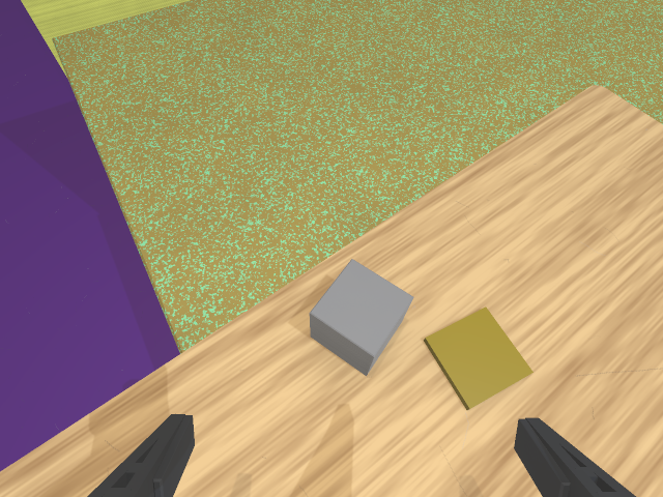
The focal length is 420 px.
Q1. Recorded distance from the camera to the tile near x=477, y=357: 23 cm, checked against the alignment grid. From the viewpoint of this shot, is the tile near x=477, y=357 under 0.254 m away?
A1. Yes.

